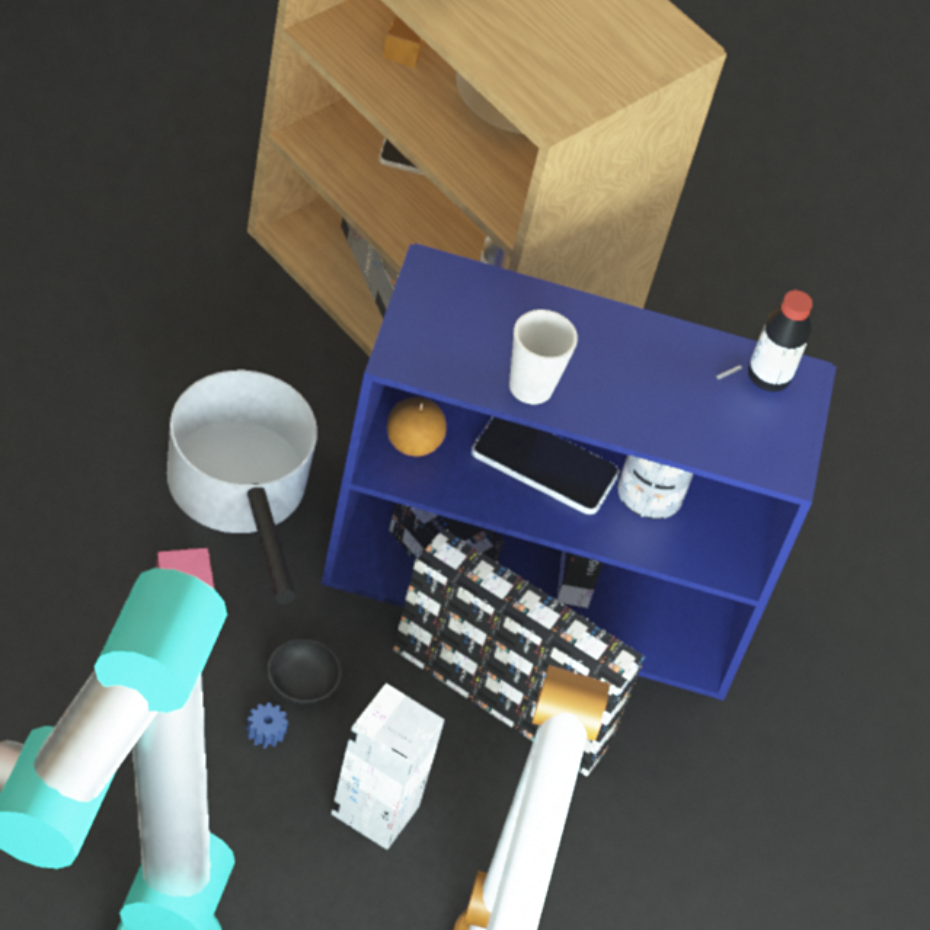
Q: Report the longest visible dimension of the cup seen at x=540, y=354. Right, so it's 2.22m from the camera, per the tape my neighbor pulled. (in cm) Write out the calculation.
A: Distance: about 222.0 cm (from the question)
Opposite edges: (515, 395), (556, 313)
Apparent size = sqrt((556 - 515)^2 + (395 - 313)^2) = 92 px
Focal length: about 2490 px
True size = distance * apparent size / focal length = 222.0 * 92 / 2490 = 8.2 cm
